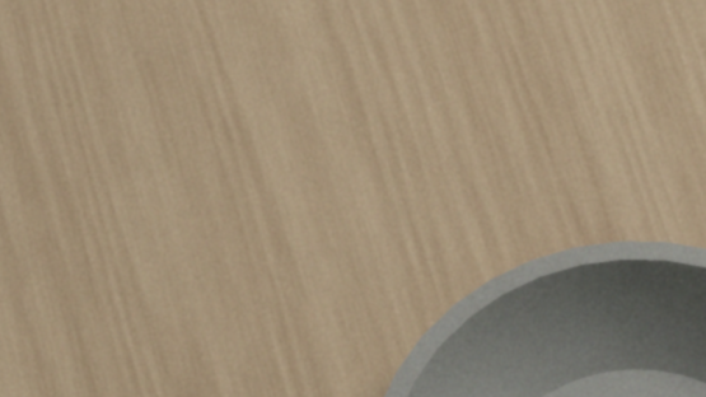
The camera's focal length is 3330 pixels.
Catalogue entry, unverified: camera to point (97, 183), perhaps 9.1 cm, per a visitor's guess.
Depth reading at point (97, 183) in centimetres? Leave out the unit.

50.4

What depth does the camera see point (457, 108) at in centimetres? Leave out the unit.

50.8

